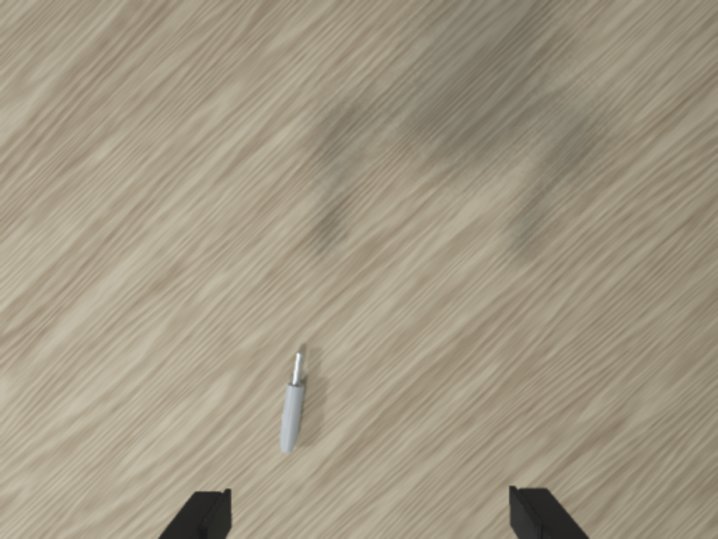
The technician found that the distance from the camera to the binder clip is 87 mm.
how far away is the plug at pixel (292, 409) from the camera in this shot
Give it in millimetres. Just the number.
254
